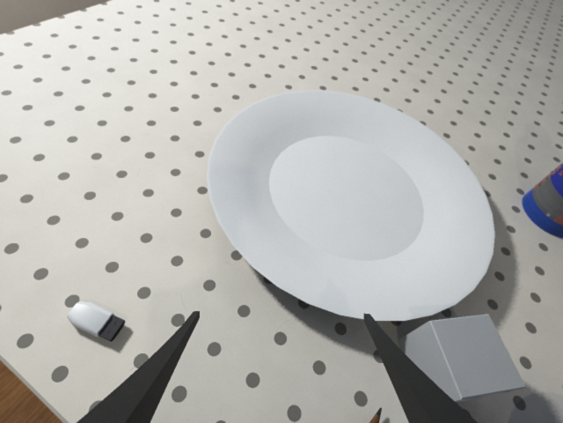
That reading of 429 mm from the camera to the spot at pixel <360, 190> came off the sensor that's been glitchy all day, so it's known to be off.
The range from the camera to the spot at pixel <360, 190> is 319 mm.
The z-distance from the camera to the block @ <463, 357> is 195 mm.
